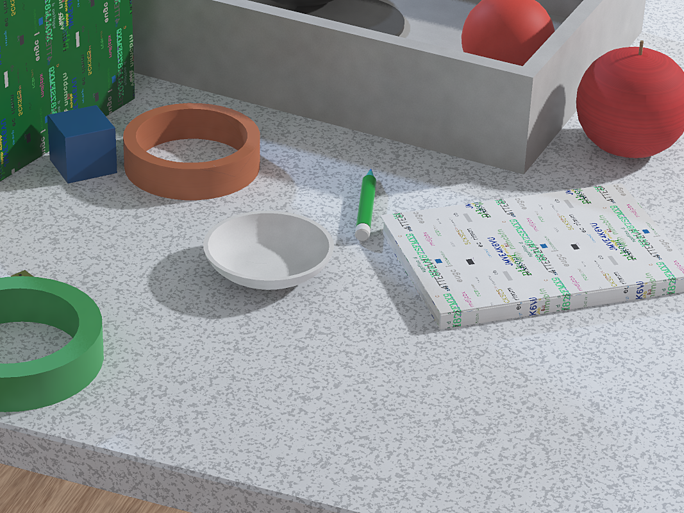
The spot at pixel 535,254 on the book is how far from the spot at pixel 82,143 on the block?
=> The distance is about 31.3 cm.
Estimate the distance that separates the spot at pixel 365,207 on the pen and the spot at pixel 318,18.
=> My estimate is 16.5 cm.
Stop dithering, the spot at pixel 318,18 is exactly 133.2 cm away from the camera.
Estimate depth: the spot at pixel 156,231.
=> Depth: 122.7 cm.
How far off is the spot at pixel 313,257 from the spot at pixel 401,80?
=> 18.3 cm
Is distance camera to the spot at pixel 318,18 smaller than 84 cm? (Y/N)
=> N
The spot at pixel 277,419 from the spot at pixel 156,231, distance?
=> I get 21.6 cm.
